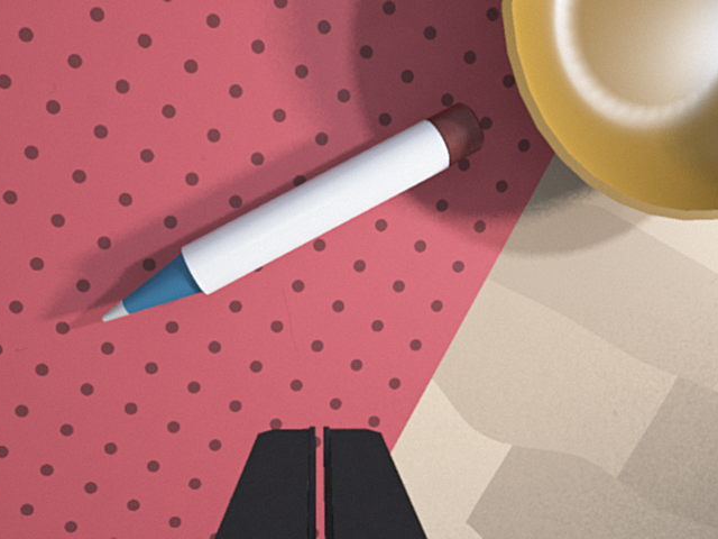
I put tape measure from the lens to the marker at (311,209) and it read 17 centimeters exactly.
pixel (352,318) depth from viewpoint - 20 centimeters
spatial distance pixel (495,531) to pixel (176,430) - 13 centimeters
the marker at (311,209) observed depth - 17 centimeters
